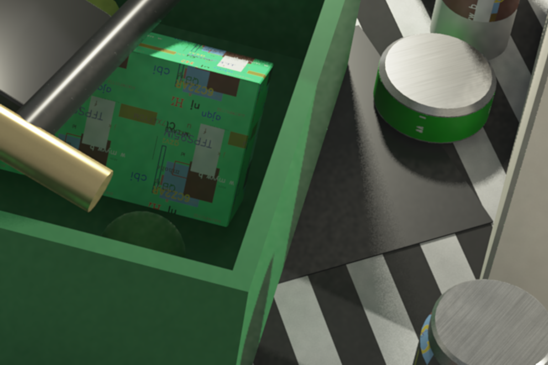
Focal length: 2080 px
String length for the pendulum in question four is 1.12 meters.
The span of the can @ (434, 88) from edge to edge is 0.08 meters.
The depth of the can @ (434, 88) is 1.46 meters.
